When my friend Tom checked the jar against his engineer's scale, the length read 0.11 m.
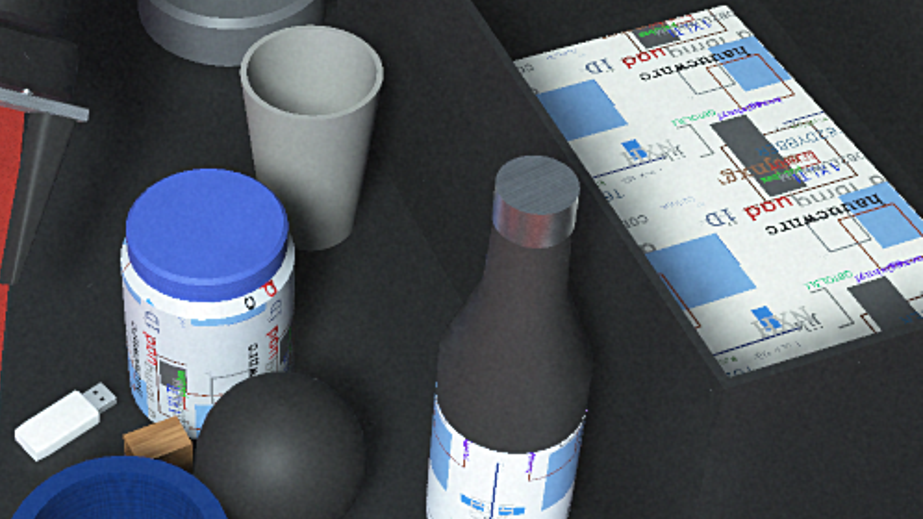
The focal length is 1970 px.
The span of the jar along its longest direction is 0.11 m.
